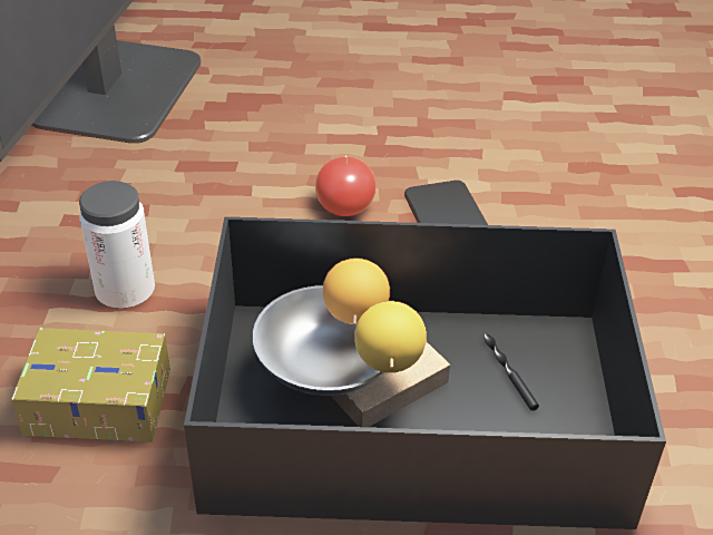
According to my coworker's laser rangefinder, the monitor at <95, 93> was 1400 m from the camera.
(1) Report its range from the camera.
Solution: I think there's been a mix-up: it looks like 1377 mm, not 1400 m.
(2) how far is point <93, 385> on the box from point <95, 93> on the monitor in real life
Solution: 555 mm.
